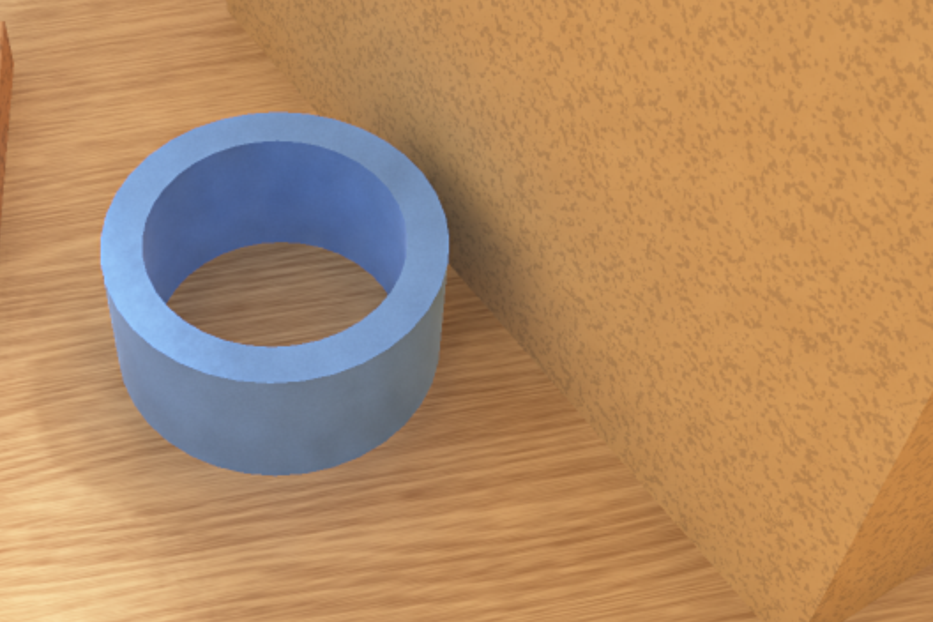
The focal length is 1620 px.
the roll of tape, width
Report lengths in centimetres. roughly 9.4 centimetres
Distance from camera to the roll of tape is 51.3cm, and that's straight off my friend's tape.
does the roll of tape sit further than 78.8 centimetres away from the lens no
